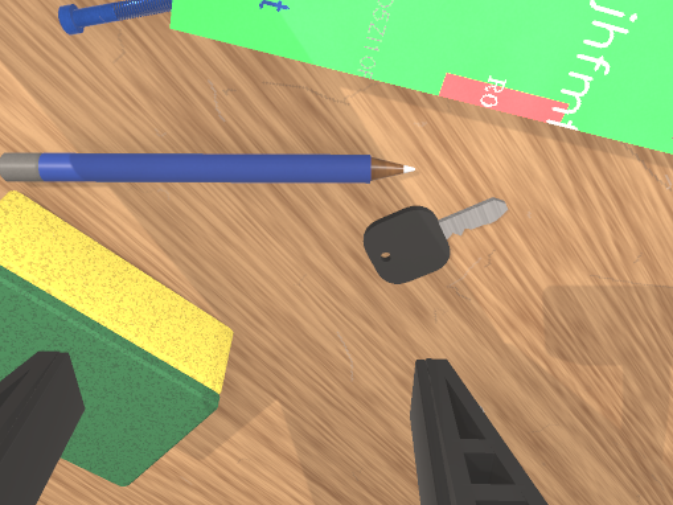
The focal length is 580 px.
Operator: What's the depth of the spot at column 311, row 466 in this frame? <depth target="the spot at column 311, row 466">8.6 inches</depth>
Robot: 8.6 inches
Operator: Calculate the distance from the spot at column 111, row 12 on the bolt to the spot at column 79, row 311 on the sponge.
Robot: 2.8 inches
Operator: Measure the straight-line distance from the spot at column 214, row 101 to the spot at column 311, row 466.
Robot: 5.6 inches
